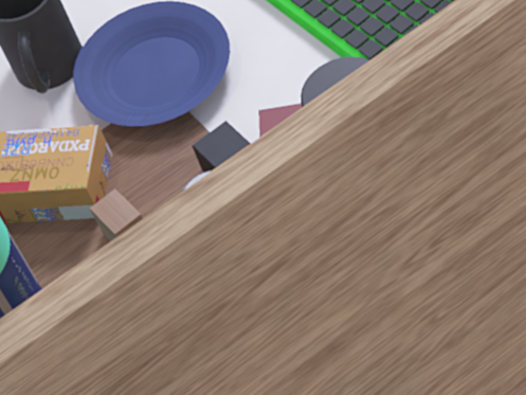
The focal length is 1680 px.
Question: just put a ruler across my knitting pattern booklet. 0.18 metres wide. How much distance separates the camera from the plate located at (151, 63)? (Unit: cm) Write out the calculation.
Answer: Physical size ≈ 14.5 cm
Endpoints: (79, 99), (223, 27)
Apparent size = √((223 − 79)² + (99 − 27)²) = 161 px
Depth = focal length × physical size / apparent size = 1680 × 14.5 / 161 = 151.3 cm
